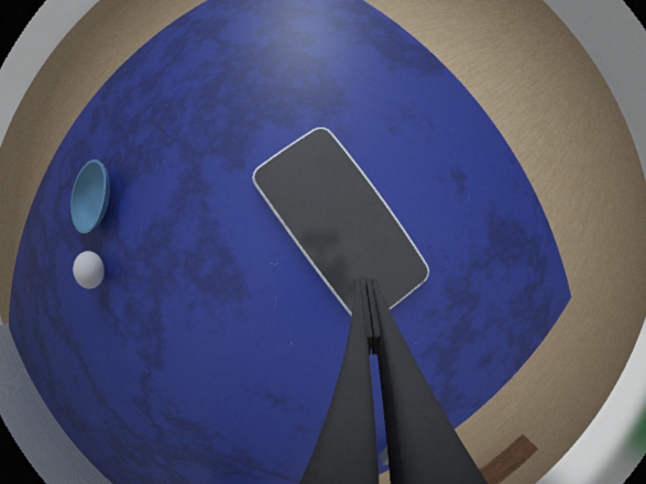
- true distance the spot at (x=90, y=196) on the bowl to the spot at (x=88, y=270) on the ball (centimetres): 9.4
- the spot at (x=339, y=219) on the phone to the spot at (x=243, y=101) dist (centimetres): 14.2
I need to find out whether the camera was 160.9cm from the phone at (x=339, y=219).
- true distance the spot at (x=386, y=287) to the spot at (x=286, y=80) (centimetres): 20.5
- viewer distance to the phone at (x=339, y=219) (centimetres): 17.6
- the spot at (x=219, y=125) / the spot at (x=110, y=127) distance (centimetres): 17.3
